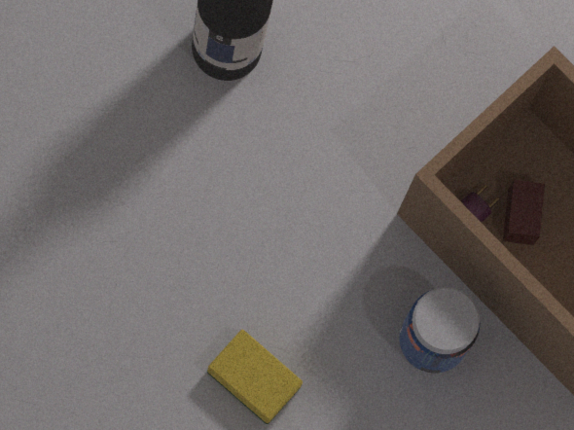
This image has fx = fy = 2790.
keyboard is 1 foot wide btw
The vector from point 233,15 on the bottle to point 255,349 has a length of 1.2 feet.
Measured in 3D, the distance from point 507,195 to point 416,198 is 0.5 feet.
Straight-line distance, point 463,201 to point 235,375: 1 foot.
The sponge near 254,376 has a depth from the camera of 9.5 feet.
